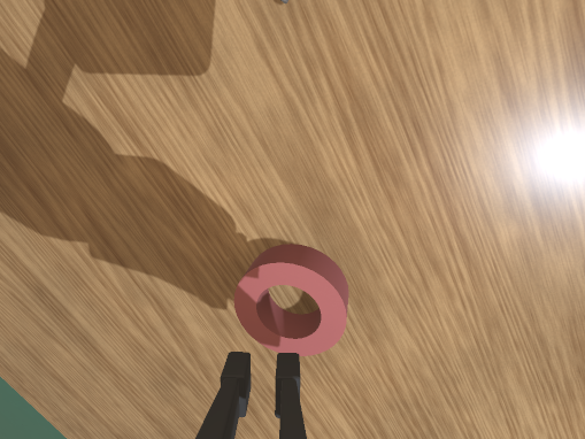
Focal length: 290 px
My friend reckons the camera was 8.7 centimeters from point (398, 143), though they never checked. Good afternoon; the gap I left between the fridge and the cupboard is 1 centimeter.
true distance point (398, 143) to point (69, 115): 15.6 centimeters
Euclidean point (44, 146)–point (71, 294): 10.2 centimeters
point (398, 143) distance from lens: 11.7 centimeters
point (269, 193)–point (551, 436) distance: 20 centimeters
